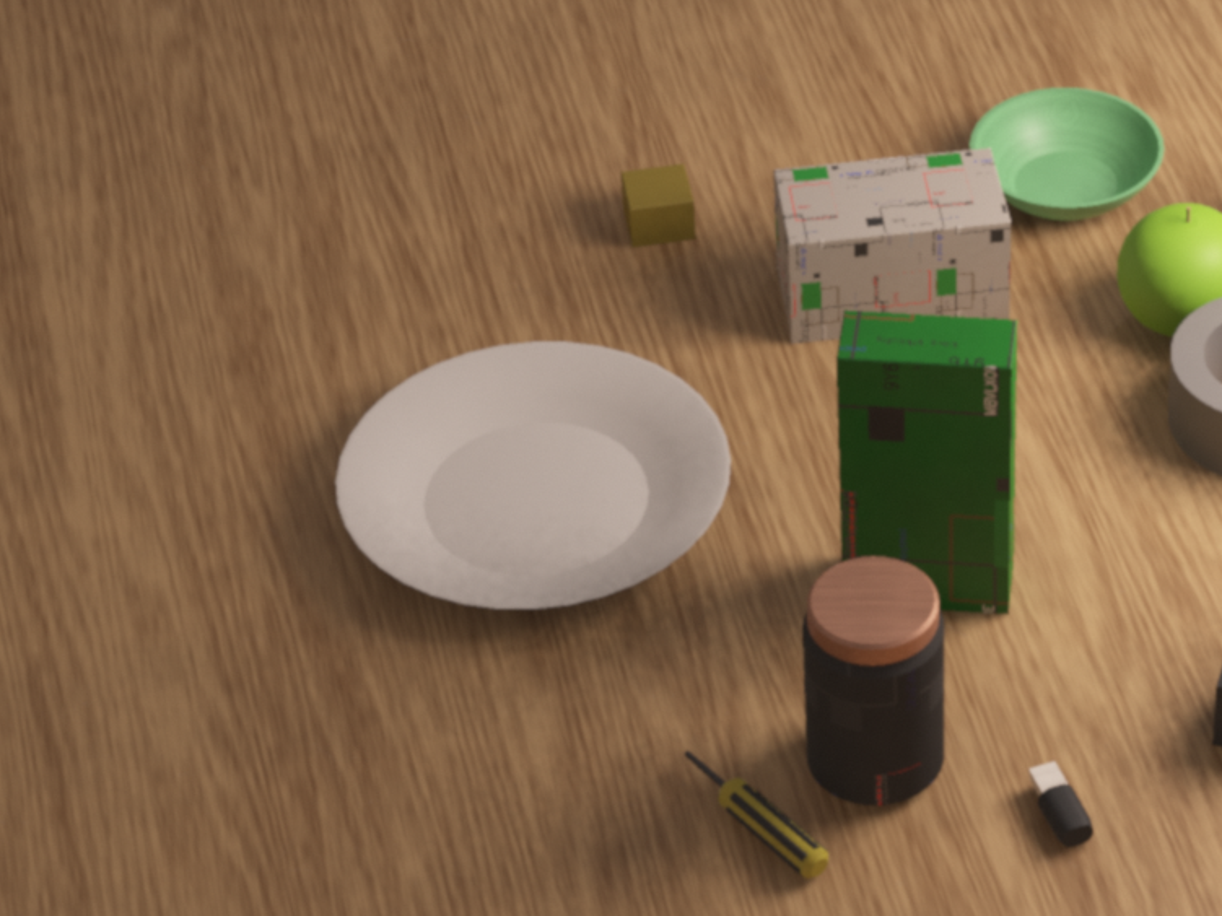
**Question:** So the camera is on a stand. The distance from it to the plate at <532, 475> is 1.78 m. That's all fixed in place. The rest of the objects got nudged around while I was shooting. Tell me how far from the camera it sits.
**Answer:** 1.78 m

